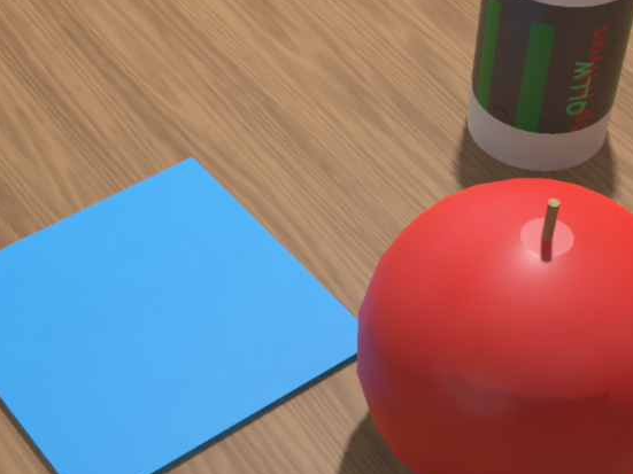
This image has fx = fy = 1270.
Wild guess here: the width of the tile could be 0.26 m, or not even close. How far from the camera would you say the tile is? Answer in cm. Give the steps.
Actual size ≈ 9.3 cm
Opposite edges: (3, 403), (277, 241)
Size in the image = √((277 - 3)² + (403 - 241)²) = 318 px
Depth = focal length × actual size / size in the image = 1270 × 9.3 / 318 = 37.1 cm
